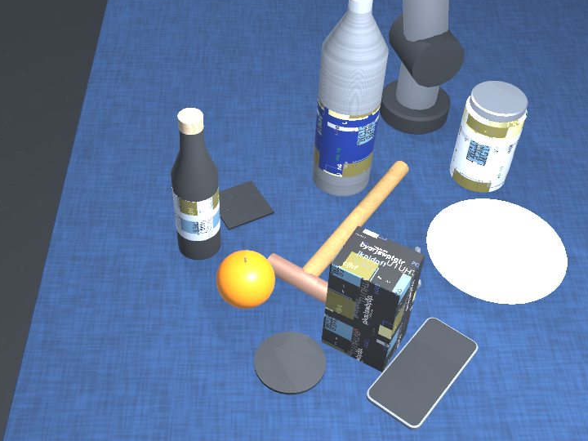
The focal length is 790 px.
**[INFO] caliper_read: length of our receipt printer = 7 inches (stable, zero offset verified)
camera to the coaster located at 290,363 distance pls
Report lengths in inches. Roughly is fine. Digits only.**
38

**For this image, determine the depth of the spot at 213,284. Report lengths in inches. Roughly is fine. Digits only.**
42

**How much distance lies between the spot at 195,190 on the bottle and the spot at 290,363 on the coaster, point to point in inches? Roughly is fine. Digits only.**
10

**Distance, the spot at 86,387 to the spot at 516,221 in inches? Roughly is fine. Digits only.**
25

